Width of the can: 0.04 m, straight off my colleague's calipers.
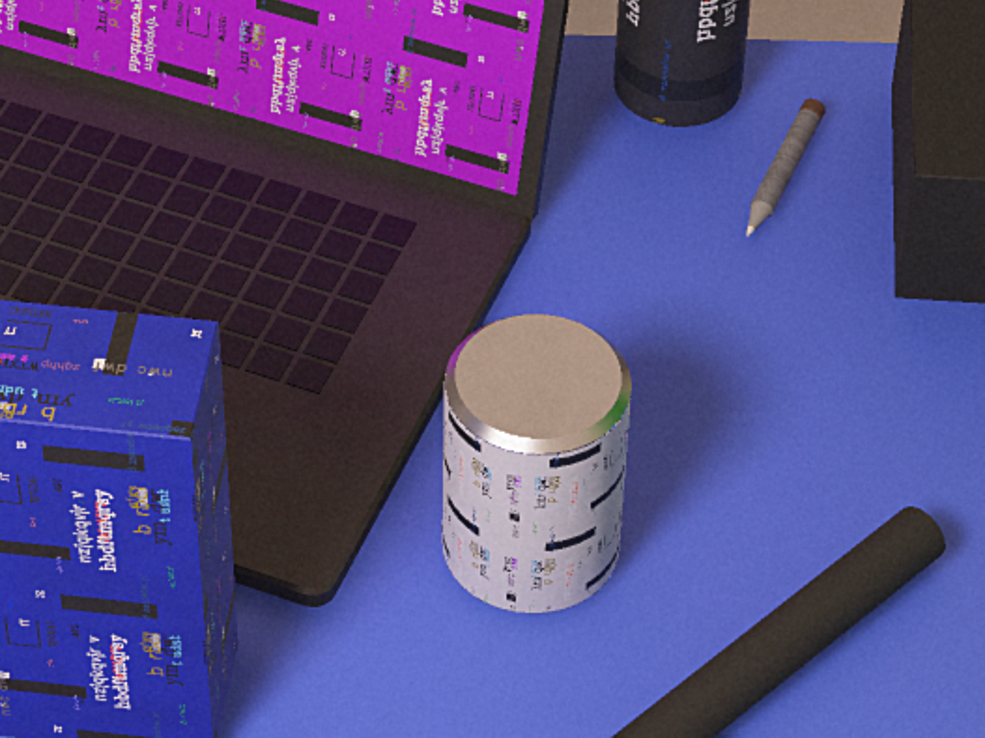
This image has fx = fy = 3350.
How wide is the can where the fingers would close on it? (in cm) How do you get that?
Physical size = 4.0 cm, as given
There's nothing to calculate: the width is 4.0 cm.
